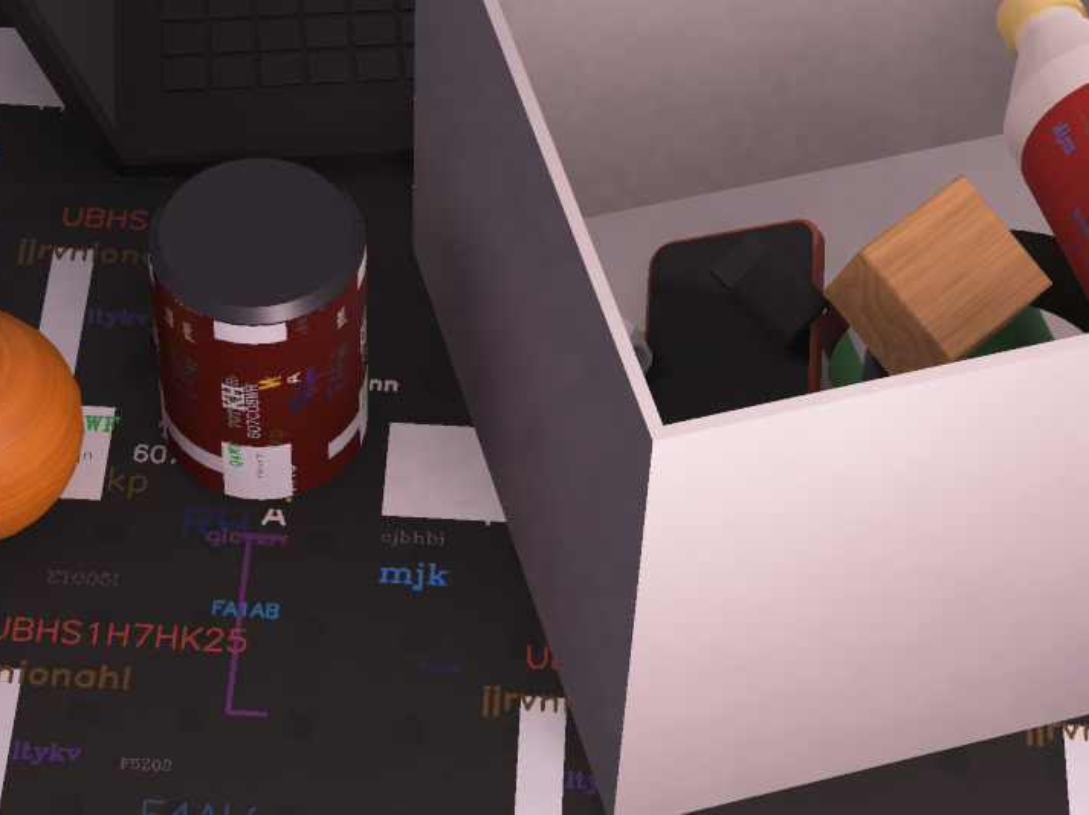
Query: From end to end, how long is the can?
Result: Roughly 125 mm.
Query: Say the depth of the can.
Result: Roughly 1075 mm.
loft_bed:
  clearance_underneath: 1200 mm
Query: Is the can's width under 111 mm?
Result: Yes.
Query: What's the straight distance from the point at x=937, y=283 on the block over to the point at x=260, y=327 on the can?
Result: Roughly 225 mm.
